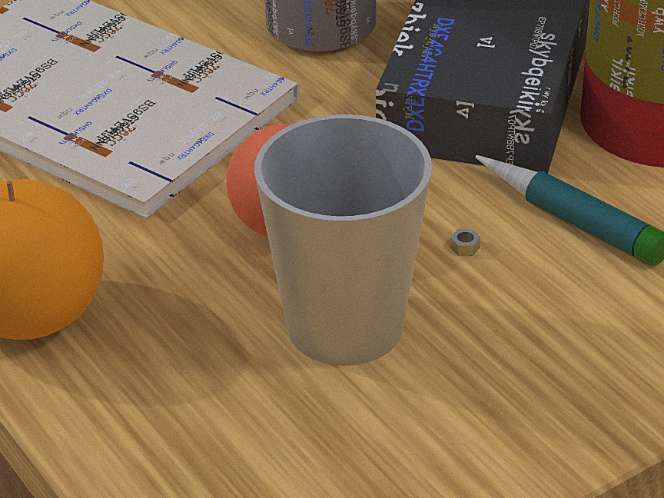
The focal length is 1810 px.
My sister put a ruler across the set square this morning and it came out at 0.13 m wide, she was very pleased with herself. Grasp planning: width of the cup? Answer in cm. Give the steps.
Distance from the camera ≈ 79.6 cm
Endpoints: (266, 225), (415, 252)
Size in the image = √((415 - 266)² + (252 - 225)²) = 151 px
Physical size = distance from the camera · size in the image / focal length = 79.6 · 151 / 1810 = 6.6 cm
